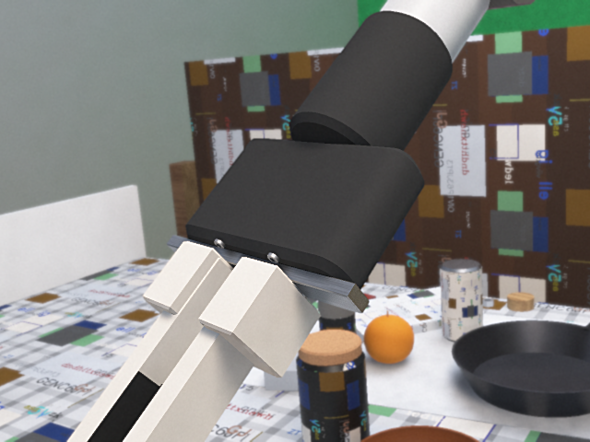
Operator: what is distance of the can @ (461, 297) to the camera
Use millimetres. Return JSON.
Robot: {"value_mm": 1051}
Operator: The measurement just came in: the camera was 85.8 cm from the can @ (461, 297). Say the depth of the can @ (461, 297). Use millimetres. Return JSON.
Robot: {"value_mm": 858}
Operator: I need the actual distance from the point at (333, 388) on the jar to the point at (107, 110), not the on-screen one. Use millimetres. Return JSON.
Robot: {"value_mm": 2952}
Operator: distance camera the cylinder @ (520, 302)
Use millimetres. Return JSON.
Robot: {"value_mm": 963}
